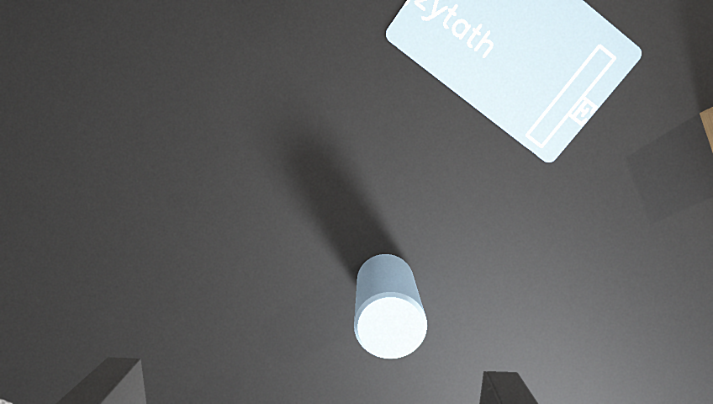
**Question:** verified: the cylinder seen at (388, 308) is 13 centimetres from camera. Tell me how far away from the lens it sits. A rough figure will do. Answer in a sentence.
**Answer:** You said it's 13 centimetres.

